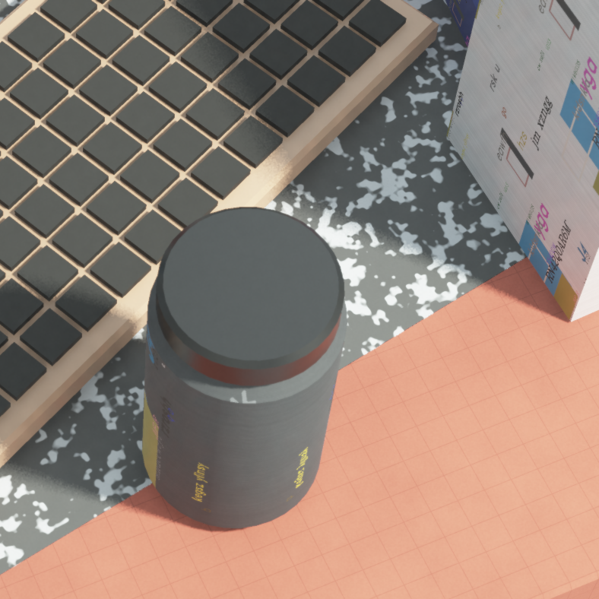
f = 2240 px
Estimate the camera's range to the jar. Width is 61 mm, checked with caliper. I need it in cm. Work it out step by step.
True size ≈ 6.1 cm (as stated)
Edges: (146, 348), (335, 386)
Size in the image = sqrt((335 - 146)^2 + (386 - 348)^2) = 193 px
Depth = focal length * true size / size in the image = 2240 * 6.1 / 193 = 70.8 cm
